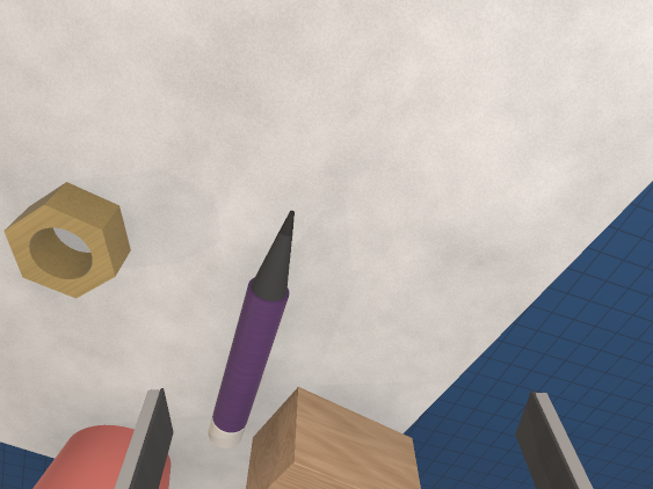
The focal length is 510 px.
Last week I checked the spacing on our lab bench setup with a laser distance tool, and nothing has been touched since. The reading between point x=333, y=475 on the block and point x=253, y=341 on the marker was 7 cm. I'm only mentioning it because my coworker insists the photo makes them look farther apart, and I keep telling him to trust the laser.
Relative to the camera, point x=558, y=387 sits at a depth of 25 cm.
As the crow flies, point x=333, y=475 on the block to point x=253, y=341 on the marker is 7 cm.
